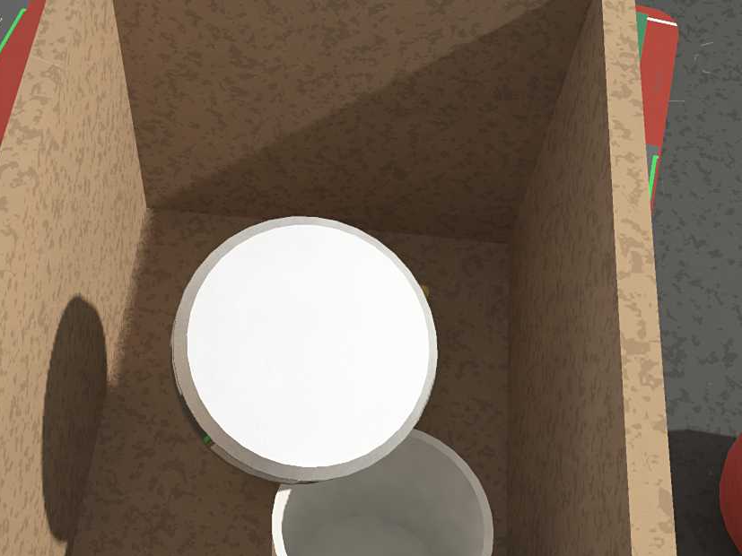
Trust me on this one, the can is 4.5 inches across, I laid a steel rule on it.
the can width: 4.5 inches
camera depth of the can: 17.8 inches
